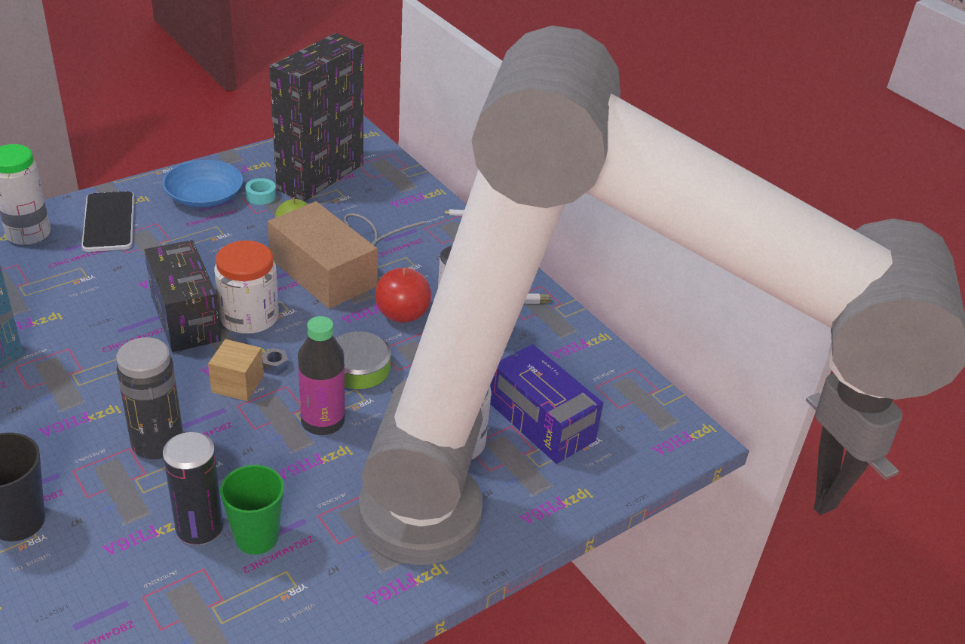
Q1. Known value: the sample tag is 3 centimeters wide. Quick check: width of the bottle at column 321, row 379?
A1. about 5.4 centimeters

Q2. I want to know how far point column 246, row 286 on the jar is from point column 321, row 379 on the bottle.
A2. about 21.4 centimeters

